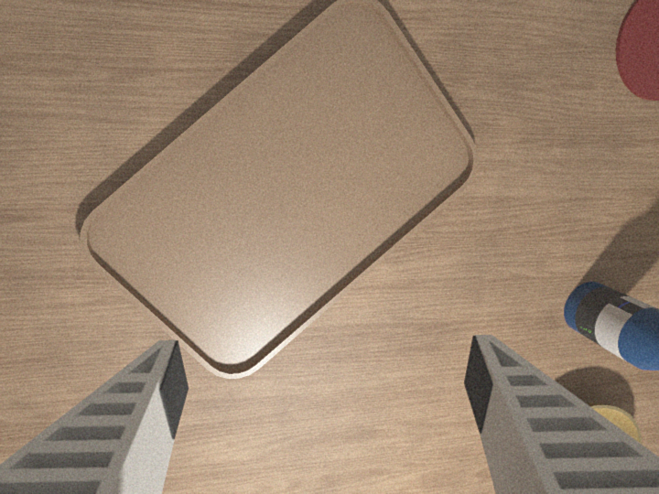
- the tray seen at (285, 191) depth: 14in
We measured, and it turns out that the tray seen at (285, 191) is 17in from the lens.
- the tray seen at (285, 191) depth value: 17in
